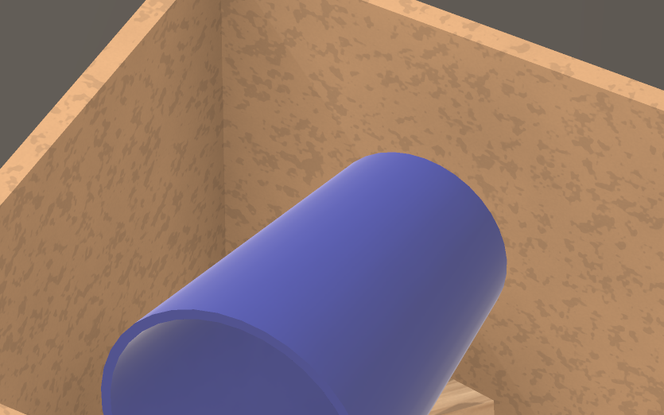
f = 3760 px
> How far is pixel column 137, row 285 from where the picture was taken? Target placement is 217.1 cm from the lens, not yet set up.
It's about 114.5 cm away.
